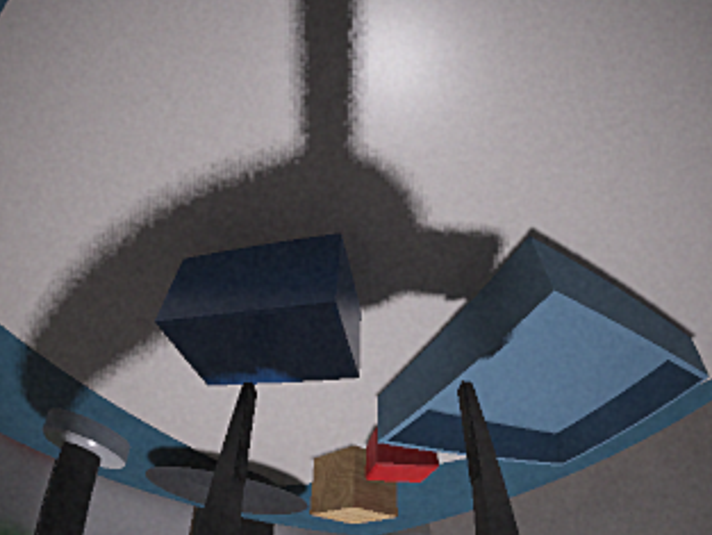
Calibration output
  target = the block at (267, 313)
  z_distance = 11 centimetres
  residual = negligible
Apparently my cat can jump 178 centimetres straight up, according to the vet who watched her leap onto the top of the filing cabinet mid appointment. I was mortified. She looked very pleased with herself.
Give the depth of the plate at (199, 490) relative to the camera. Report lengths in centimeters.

35.6 centimetres.

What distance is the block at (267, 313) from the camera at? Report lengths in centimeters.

11 centimetres.

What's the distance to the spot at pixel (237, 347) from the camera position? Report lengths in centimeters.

12.2 centimetres.

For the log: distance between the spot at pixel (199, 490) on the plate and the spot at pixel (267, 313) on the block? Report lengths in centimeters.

36.9 centimetres.

